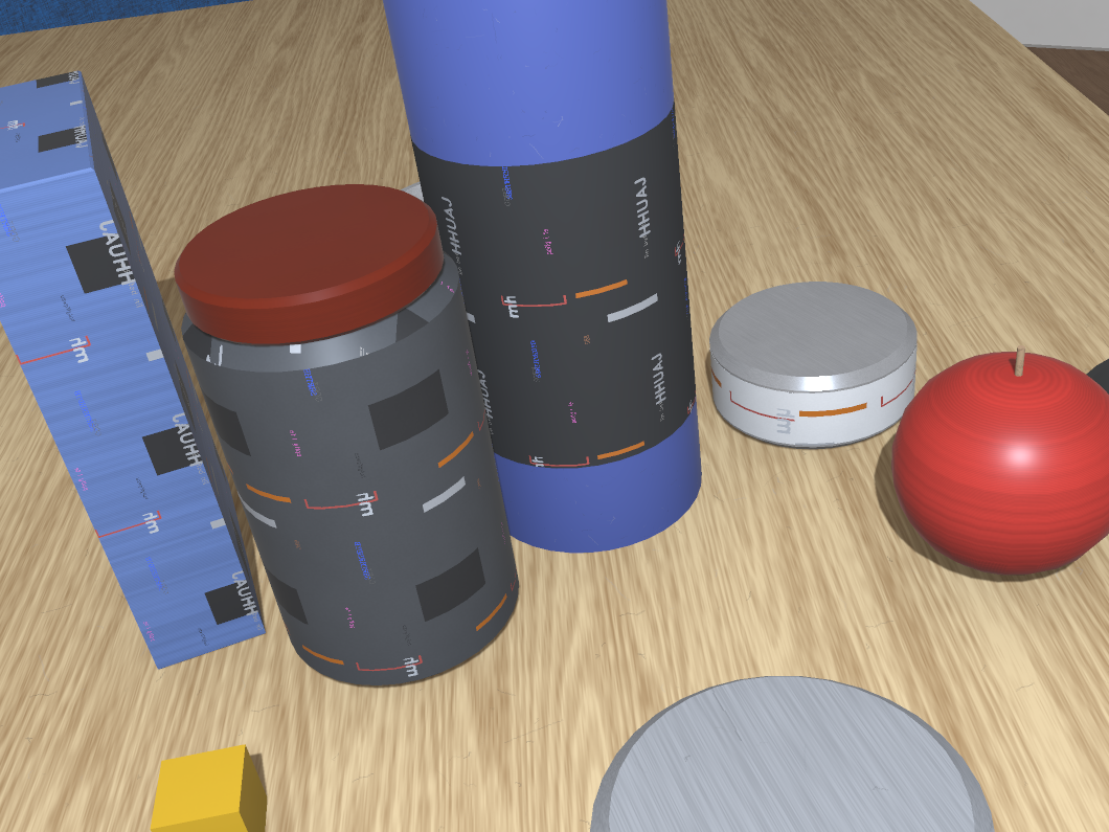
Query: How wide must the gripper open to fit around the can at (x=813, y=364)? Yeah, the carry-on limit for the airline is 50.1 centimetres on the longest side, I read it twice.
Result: around 8.1 centimetres
